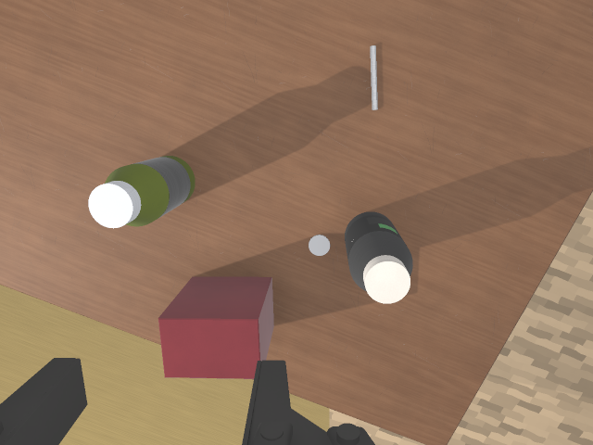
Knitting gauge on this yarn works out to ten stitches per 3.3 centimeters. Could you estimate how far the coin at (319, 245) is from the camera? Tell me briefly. Relative to the camera, the coin at (319, 245) sits at a depth of 39.7 centimeters.
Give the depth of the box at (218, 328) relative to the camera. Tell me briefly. The camera is separated from the box at (218, 328) by 32.7 centimeters.
